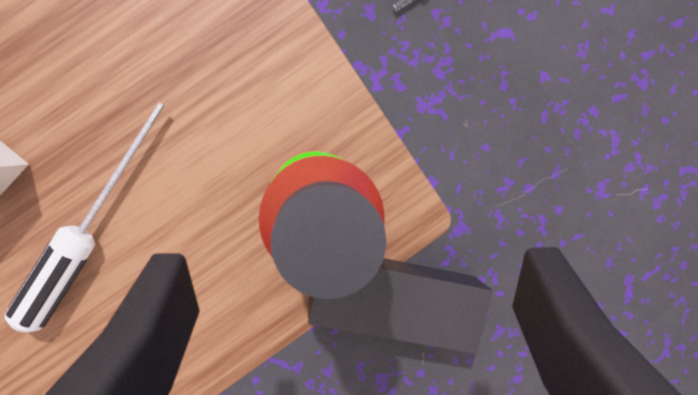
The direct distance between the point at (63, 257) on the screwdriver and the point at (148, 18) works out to 118 mm.
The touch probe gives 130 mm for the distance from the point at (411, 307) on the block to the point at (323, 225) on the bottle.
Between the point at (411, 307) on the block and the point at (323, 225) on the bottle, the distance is 130 mm.
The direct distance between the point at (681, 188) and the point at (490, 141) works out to 123 mm.
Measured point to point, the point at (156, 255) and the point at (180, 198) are 133 mm apart.
